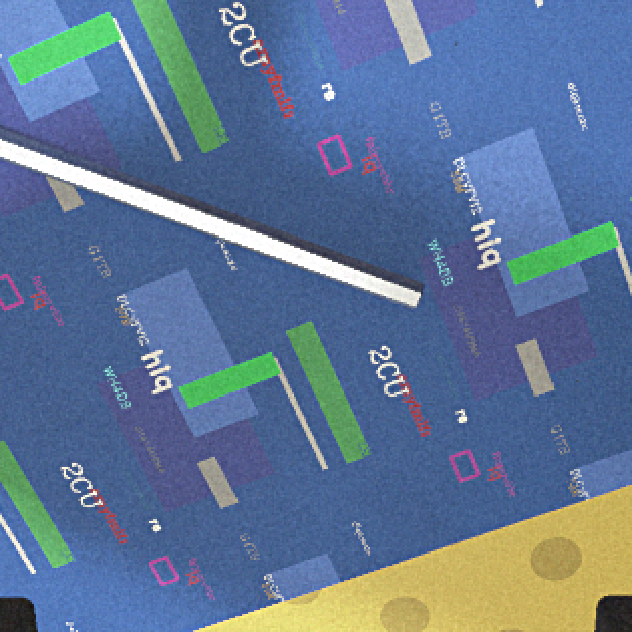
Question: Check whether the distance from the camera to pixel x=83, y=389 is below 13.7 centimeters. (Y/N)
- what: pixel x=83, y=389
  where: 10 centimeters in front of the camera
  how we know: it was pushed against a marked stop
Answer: Y

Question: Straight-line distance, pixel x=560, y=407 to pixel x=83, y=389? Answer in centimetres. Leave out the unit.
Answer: 5

